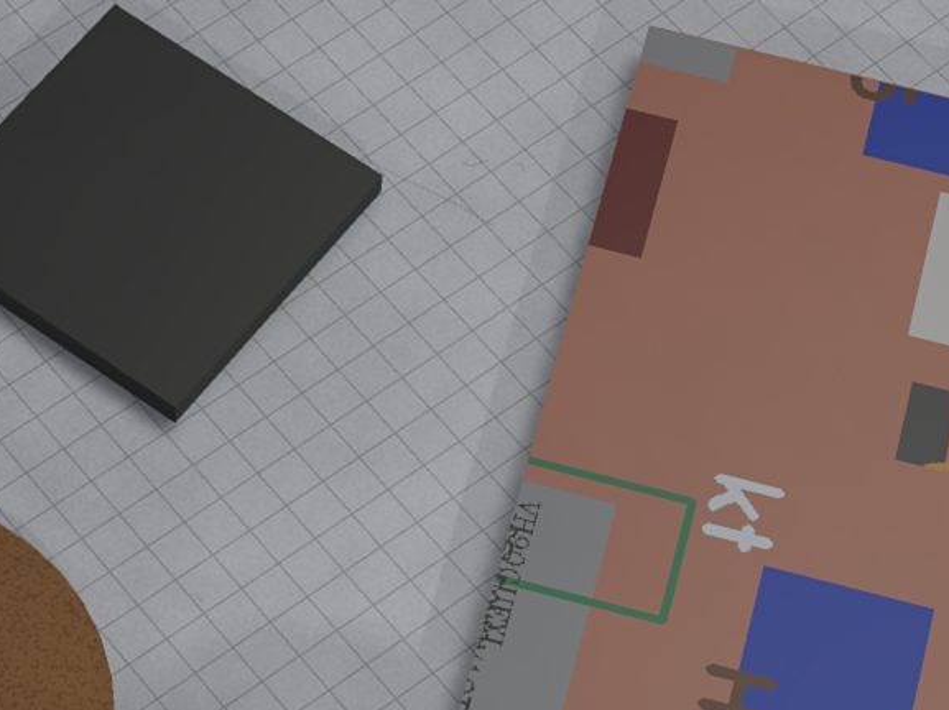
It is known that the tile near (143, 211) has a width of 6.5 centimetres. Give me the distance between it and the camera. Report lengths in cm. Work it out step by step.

Real size = 6.5 cm (as stated)
Opposite edges: (7, 115), (282, 301)
Apparent size = sqrt((282 - 7)^2 + (301 - 115)^2) = 332 px
Focal length ≈ 3640 px
Distance = focal length * real size / apparent size = 3640 * 6.5 / 332 = 71.3 cm
